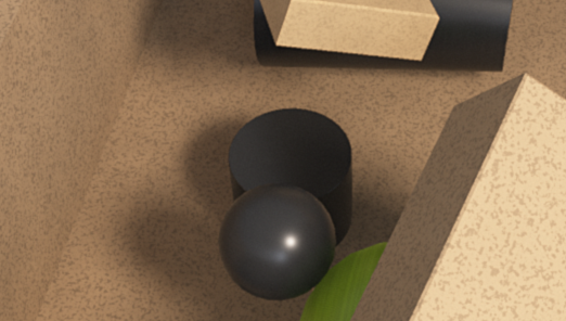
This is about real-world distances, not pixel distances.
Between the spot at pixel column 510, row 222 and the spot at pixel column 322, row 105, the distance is 0.22 m.
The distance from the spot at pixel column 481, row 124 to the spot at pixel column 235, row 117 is 0.2 m.
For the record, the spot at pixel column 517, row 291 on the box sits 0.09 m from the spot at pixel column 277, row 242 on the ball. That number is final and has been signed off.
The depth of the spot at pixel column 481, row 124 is 0.36 m.
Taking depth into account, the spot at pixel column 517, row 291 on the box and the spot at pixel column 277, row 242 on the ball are 0.09 m apart.
